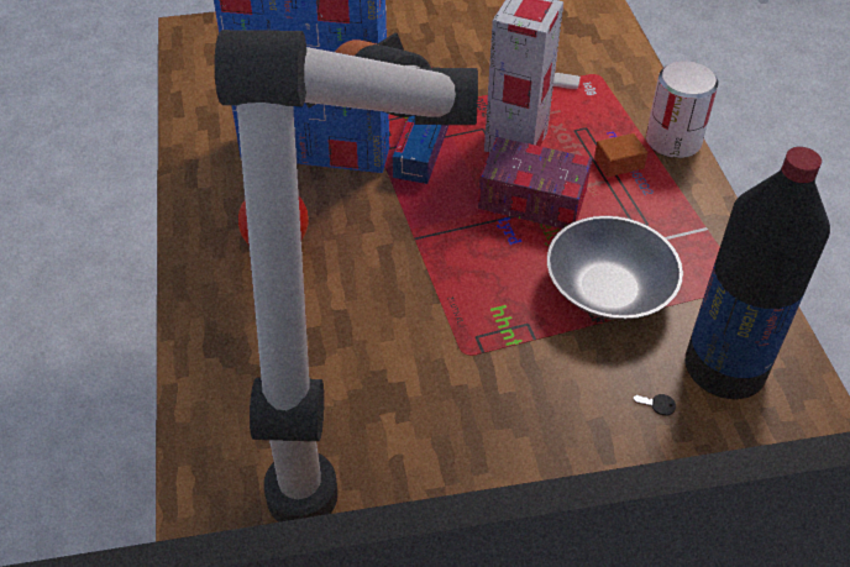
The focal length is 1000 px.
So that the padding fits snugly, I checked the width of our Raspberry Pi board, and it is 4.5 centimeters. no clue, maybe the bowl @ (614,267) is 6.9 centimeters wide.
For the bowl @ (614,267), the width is 15 centimeters.
